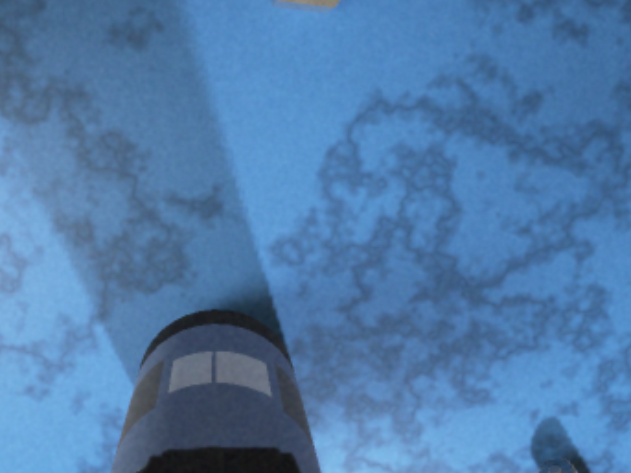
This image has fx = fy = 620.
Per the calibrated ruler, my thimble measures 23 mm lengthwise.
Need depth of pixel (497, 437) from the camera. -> Around 266 mm.
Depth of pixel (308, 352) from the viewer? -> Around 245 mm.
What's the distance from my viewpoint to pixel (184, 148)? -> Around 218 mm.
